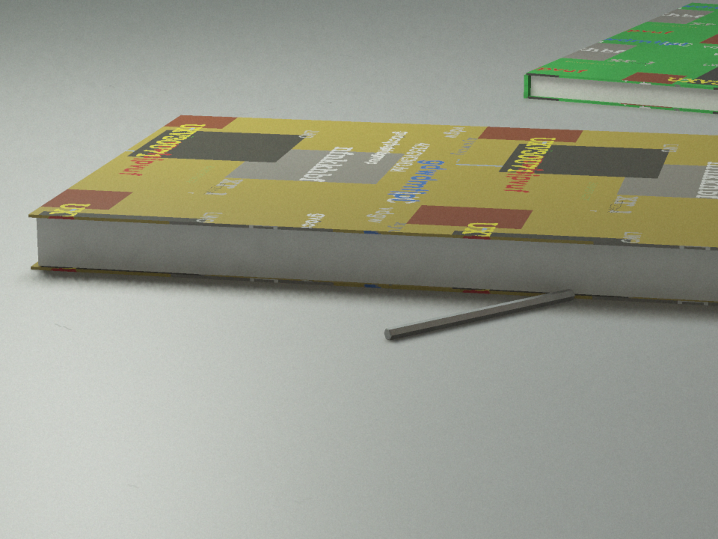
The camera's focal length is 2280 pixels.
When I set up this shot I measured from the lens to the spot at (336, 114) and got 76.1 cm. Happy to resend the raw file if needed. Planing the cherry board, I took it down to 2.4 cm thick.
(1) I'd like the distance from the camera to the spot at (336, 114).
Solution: 76.1 cm
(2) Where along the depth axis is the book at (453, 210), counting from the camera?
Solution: Around 56.7 cm
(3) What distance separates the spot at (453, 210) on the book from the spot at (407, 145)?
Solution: Around 8 cm
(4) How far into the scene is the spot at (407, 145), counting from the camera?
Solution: Around 64.3 cm
